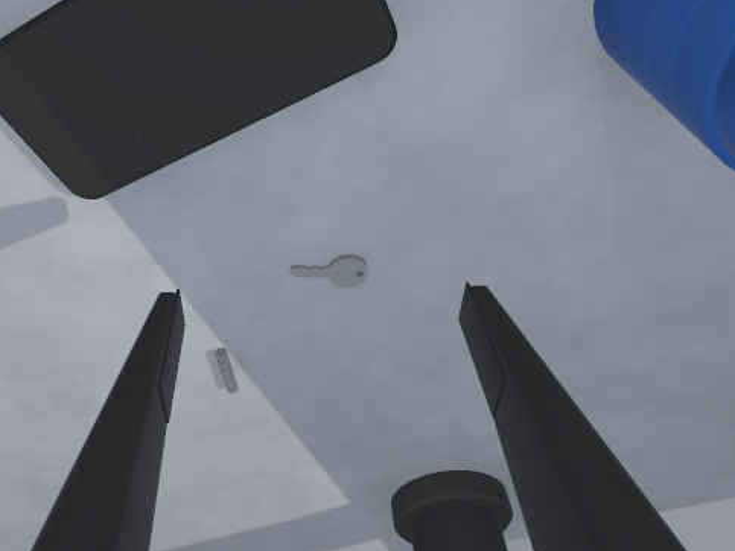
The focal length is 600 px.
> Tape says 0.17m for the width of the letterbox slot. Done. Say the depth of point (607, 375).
0.405m
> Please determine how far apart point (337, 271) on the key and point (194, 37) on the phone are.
0.141m
